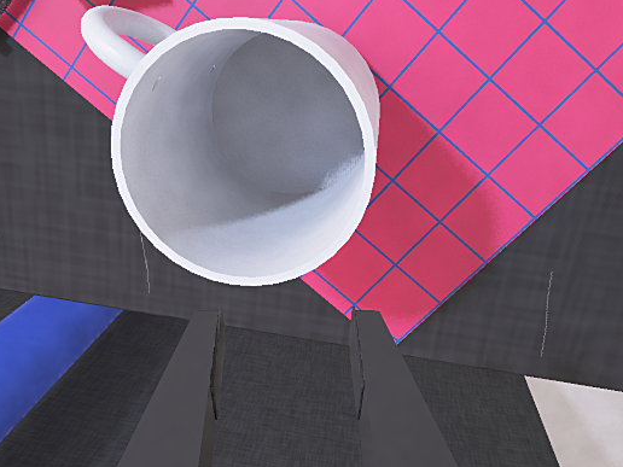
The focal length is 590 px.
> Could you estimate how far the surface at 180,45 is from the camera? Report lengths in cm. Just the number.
17.7
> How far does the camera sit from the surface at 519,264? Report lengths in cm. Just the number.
29.7
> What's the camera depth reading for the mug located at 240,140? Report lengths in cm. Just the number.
28.7
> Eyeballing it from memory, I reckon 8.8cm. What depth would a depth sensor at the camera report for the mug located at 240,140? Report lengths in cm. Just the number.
28.7
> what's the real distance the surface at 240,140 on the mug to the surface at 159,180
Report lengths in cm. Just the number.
8.1
